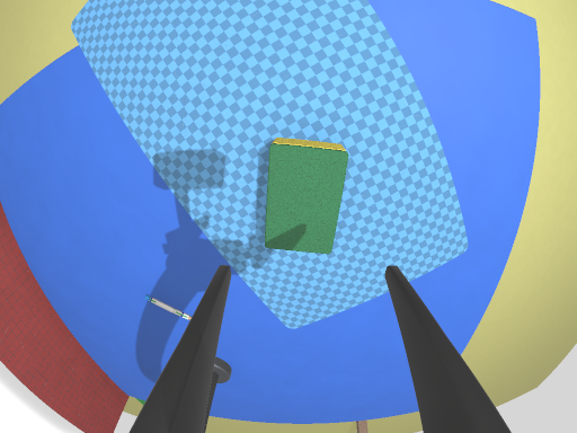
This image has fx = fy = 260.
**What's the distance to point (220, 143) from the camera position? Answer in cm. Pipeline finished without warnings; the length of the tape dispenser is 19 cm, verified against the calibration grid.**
25.8 centimetres

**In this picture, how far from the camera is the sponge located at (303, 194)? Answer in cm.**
23.4 centimetres

